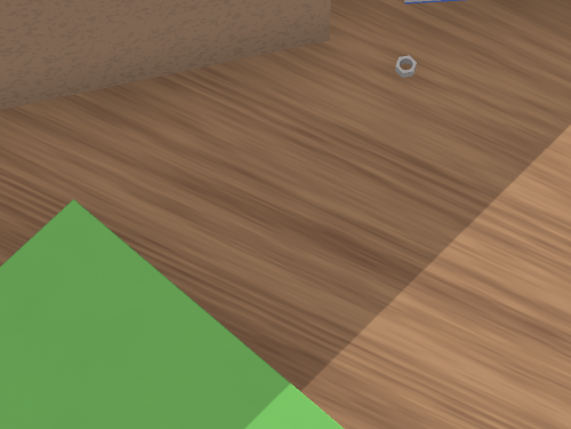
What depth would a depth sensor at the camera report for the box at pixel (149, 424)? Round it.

Roughly 3.2 meters.

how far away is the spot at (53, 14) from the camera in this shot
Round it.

Somewhere near 3.2 meters.

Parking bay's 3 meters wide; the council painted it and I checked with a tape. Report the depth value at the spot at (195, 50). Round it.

Approximately 3.3 meters.

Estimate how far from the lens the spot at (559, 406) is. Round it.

Looks like 3.2 meters.

